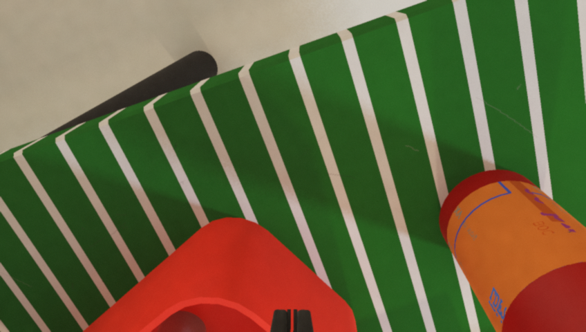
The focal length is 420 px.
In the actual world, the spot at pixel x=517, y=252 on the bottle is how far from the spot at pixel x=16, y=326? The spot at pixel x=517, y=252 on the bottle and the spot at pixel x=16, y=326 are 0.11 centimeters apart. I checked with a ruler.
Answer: I think there's been a mix-up: it looks like 31.4 centimeters, not 0.11 centimeters.
